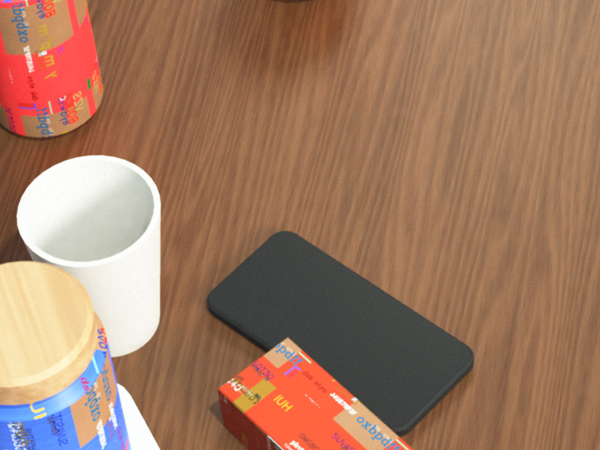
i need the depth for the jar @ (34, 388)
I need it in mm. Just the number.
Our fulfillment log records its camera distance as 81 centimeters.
810

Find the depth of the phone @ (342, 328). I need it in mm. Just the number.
1253

